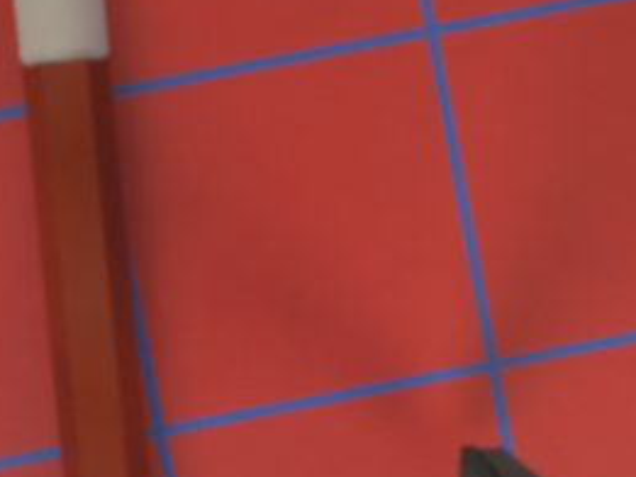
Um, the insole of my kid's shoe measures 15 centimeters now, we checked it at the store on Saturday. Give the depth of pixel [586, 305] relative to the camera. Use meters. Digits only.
0.12
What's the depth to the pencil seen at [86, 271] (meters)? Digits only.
0.097
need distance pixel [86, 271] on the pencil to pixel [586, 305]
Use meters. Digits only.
0.062
